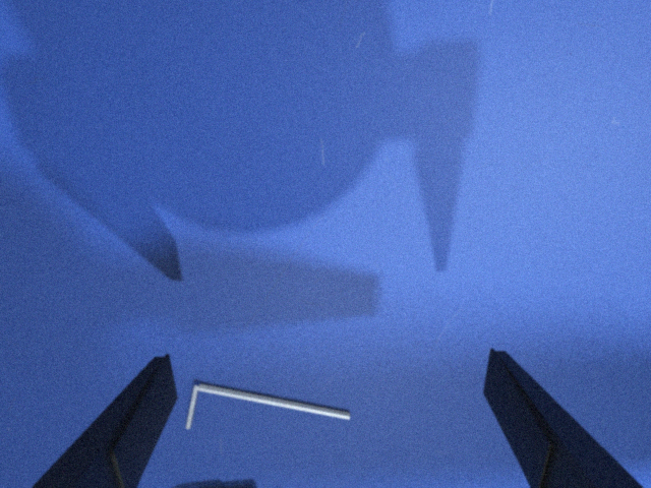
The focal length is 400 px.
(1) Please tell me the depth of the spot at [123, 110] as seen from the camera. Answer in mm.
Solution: 124 millimetres.
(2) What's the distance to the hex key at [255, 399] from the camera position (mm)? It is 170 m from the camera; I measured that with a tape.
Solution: Roughly 168 millimetres. The 170 m figure must have the wrong number or unit.
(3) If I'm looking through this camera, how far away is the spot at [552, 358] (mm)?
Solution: 166 millimetres.
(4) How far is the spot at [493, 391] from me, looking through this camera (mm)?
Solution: 111 millimetres.
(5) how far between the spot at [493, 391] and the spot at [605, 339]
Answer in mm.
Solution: 85 millimetres.
